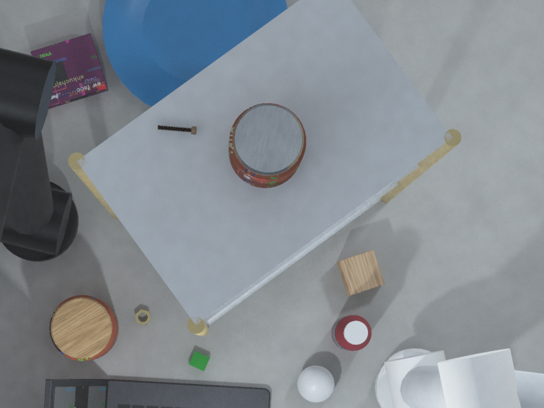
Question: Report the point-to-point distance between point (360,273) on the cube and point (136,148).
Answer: approx. 0.72 metres

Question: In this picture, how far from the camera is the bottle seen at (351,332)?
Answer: approx. 2.32 metres

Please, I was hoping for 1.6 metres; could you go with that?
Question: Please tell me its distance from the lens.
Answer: approx. 2.32 metres

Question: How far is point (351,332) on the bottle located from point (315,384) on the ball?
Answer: approx. 0.12 metres

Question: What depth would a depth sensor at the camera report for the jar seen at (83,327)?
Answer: approx. 2.34 metres

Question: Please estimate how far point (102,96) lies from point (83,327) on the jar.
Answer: approx. 0.33 metres

